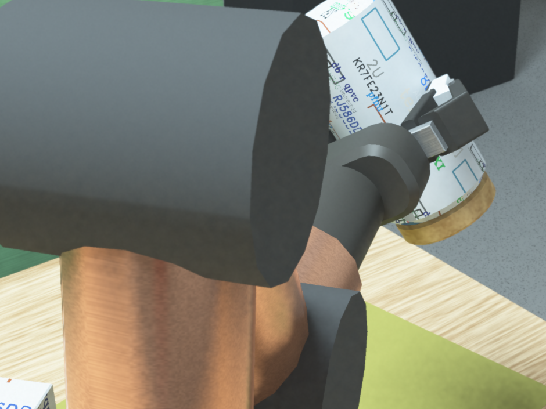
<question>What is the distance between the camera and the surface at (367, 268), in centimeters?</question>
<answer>97.2 cm</answer>
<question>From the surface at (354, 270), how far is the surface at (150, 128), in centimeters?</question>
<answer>23.9 cm</answer>
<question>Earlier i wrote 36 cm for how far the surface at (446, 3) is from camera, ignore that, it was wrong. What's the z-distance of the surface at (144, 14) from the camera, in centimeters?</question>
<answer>30.1 cm</answer>
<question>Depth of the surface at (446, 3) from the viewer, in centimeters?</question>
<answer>286 cm</answer>
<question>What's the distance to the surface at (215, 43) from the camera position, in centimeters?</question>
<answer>28.6 cm</answer>
